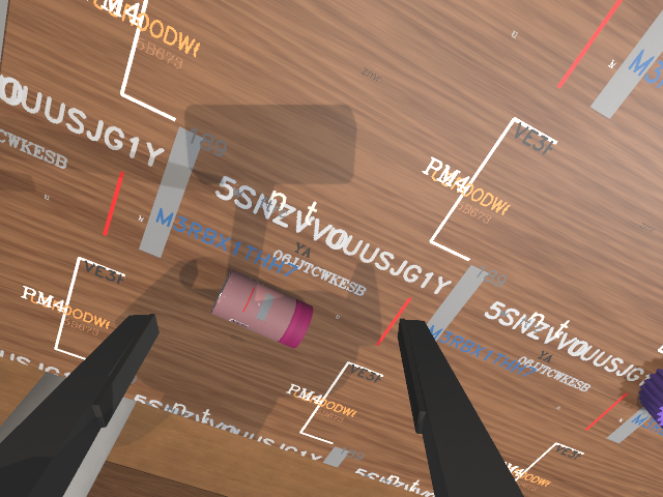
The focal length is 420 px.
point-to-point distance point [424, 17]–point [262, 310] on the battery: 15.7 cm
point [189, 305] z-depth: 24.9 cm
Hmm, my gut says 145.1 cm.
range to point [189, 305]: 24.9 cm
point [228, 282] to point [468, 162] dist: 13.6 cm
